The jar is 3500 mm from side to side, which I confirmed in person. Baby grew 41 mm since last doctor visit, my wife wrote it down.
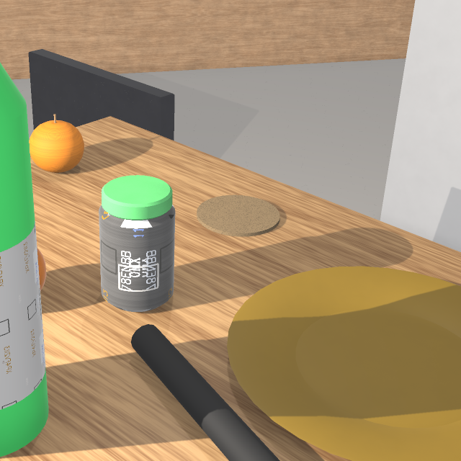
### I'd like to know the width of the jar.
That 3500 mm doesn't fit this picture. I'd estimate 62 mm.

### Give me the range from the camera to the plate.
Looks like 633 mm.

